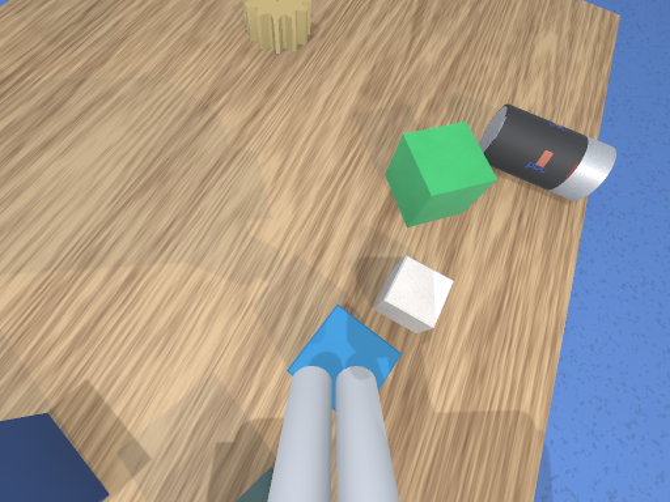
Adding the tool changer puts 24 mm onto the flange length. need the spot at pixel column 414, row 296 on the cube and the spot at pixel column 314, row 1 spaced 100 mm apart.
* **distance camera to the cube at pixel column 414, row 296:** 139 mm
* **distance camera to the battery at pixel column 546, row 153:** 169 mm
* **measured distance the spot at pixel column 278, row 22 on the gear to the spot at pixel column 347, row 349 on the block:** 194 mm
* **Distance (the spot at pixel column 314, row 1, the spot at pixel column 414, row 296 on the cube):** 228 mm
